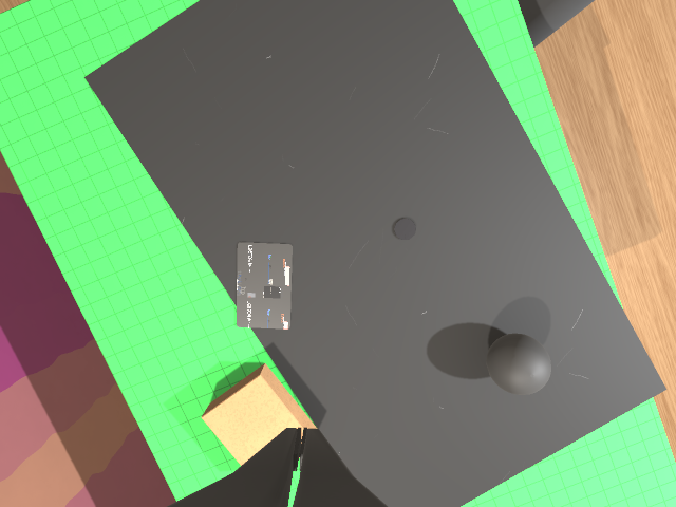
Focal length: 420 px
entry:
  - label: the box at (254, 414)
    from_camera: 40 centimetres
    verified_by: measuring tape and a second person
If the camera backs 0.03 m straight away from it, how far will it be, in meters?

0.43

